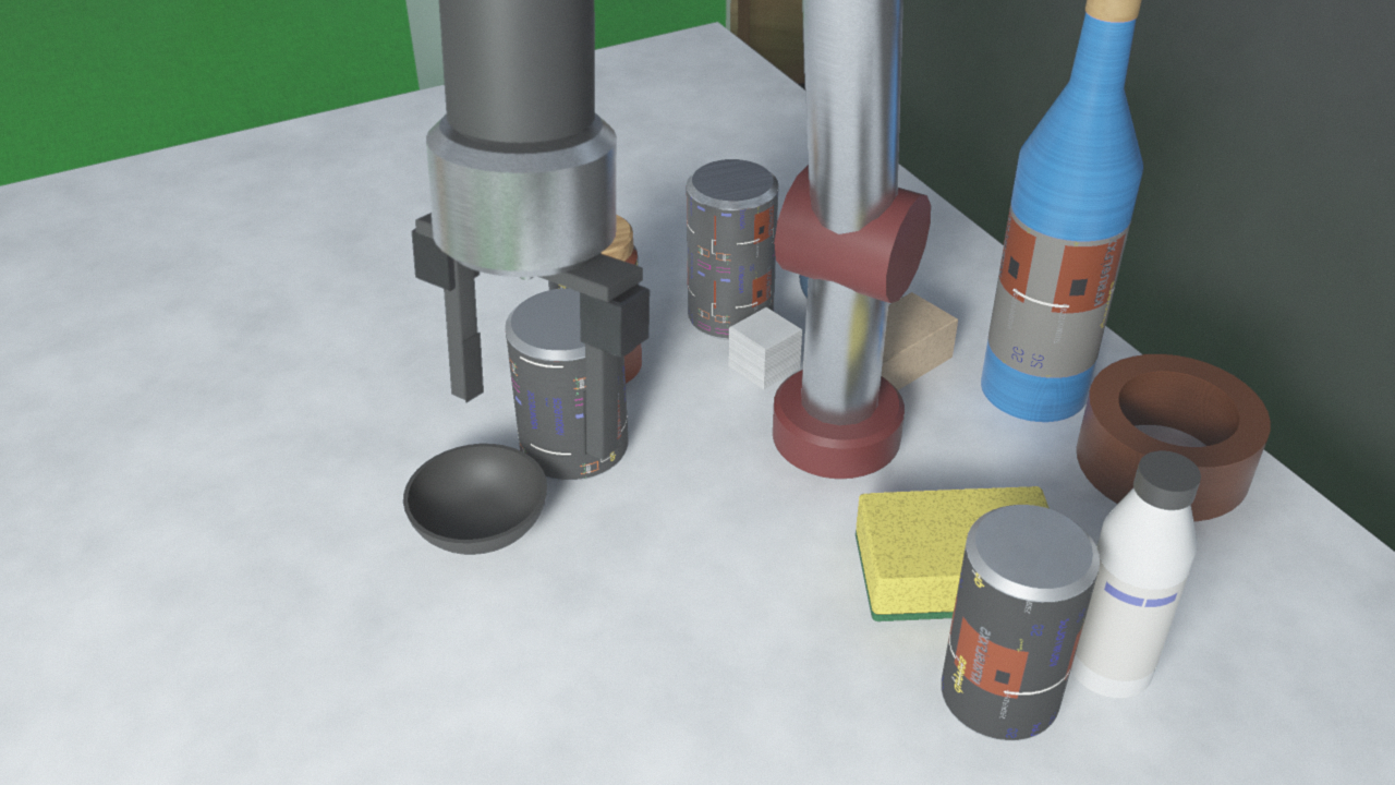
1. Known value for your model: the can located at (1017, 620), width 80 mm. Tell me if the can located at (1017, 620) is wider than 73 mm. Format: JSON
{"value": true}
